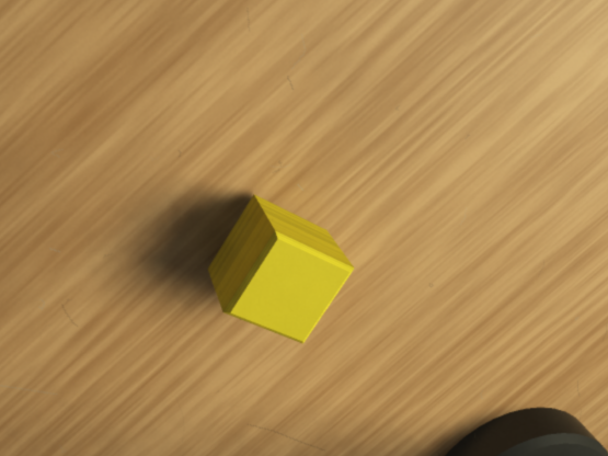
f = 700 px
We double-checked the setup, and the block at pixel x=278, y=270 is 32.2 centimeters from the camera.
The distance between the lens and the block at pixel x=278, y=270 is 32.2 centimeters.
